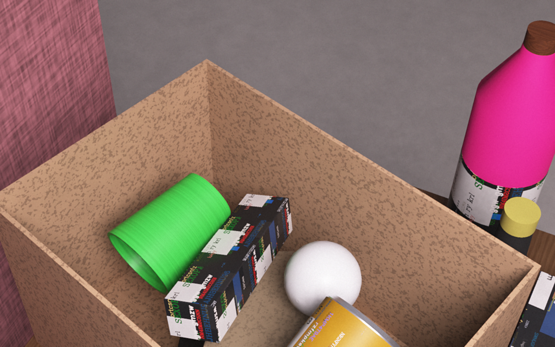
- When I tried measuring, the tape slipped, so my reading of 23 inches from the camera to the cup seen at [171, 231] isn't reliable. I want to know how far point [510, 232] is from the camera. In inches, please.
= 26.9
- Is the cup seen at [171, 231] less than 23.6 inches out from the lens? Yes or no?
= No.
